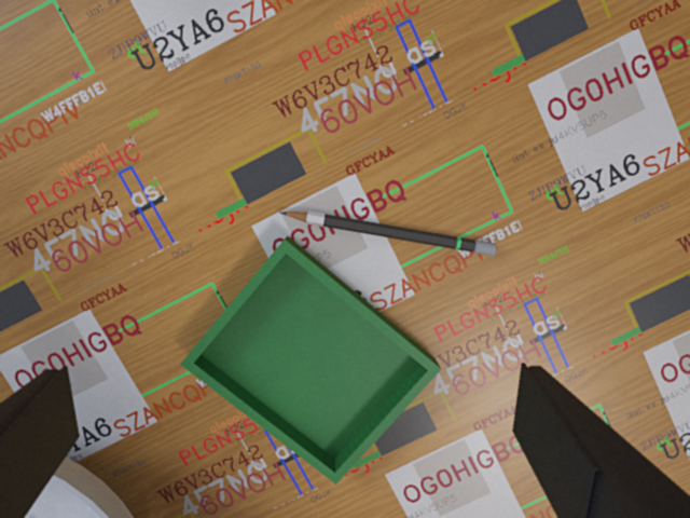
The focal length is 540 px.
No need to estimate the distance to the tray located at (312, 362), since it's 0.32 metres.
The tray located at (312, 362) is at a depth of 0.32 metres.
